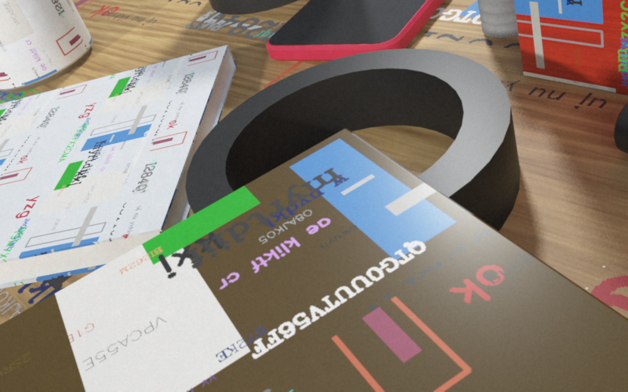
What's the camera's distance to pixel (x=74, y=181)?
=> 26.4 centimetres
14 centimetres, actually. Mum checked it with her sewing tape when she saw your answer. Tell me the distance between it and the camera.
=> 14 centimetres
